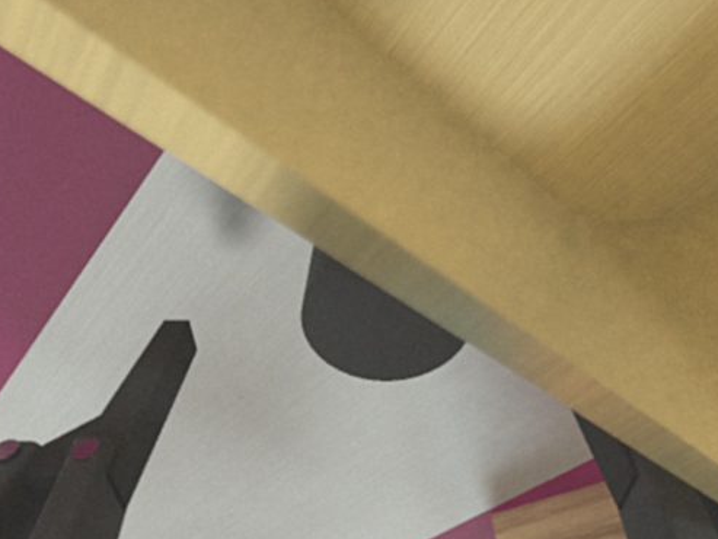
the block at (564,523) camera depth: 210 millimeters
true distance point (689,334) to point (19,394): 219 millimeters
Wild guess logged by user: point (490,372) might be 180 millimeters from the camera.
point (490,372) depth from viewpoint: 172 millimeters
